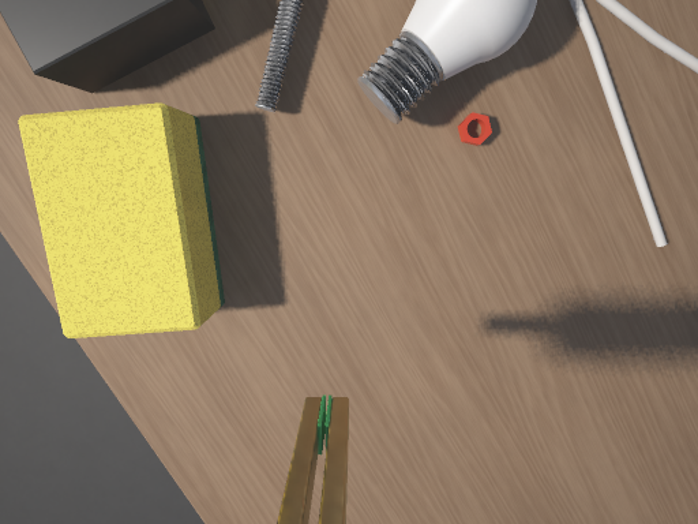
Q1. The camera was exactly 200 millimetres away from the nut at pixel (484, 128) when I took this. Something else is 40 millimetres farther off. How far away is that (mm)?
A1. Going by the figure you gave, it's 240 millimetres.

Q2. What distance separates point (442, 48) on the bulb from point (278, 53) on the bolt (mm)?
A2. 71 millimetres

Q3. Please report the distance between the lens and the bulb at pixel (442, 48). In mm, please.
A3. The camera is 165 millimetres from the bulb at pixel (442, 48).

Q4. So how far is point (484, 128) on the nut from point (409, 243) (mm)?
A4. I get 64 millimetres.

